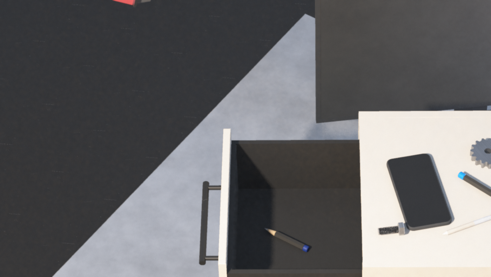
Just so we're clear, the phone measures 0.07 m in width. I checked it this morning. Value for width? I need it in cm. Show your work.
Real size = 7.0 cm (your figure)
Answer: 7.0 cm
